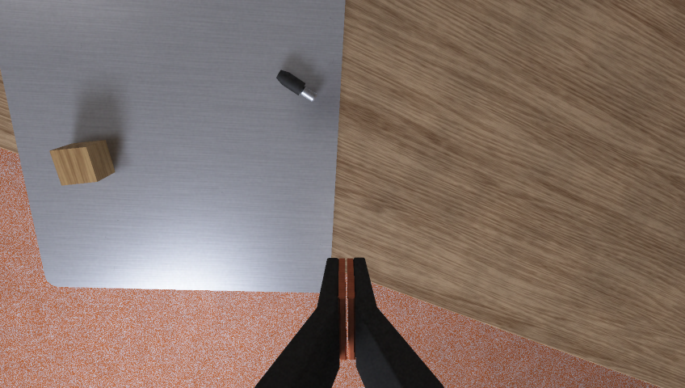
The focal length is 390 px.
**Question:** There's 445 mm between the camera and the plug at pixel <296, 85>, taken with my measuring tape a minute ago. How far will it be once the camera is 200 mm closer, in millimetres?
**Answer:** 245 mm.

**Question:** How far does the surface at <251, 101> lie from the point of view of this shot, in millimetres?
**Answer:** 464 mm.

